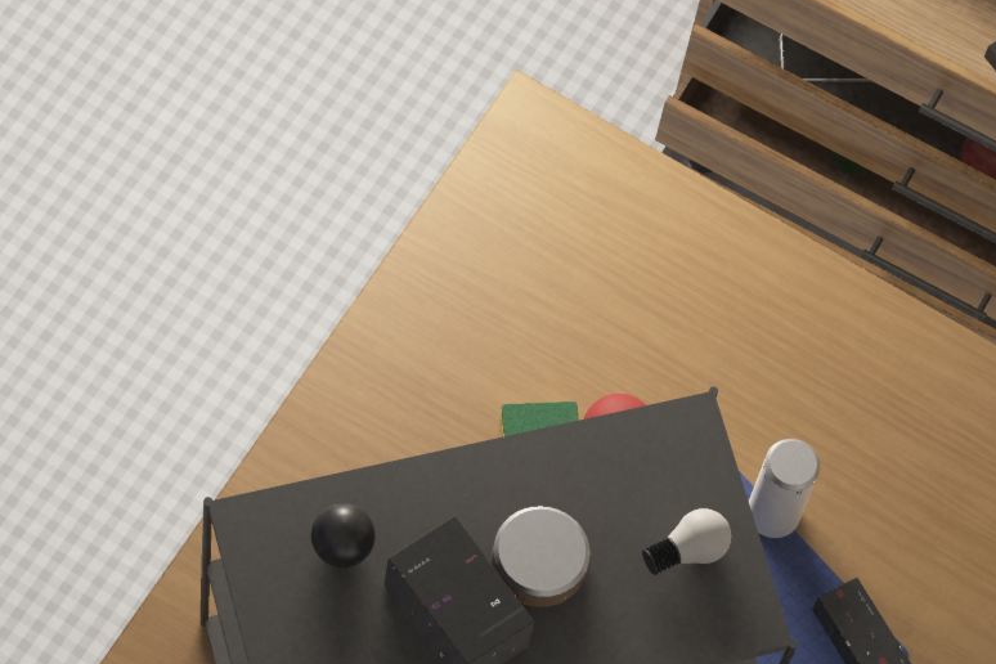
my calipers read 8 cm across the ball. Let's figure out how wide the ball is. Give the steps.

True span = 8.0 cm, as given
No estimate is needed, so the answer is 8.0 cm.
